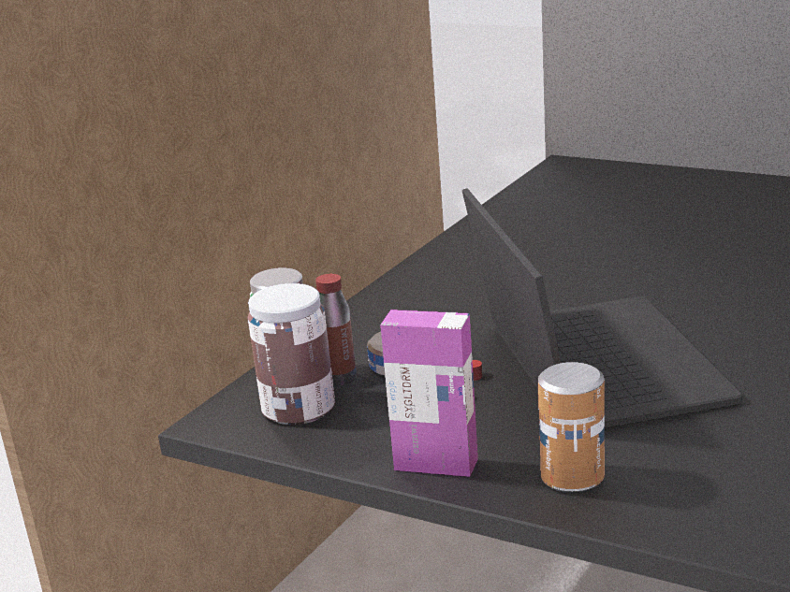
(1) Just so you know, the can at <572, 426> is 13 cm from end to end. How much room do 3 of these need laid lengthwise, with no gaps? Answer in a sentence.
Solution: That comes to 39 cm.
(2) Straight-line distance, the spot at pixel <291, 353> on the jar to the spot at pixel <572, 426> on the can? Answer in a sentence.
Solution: It comes to 34 cm.
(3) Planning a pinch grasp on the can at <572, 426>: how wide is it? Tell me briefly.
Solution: 6 cm
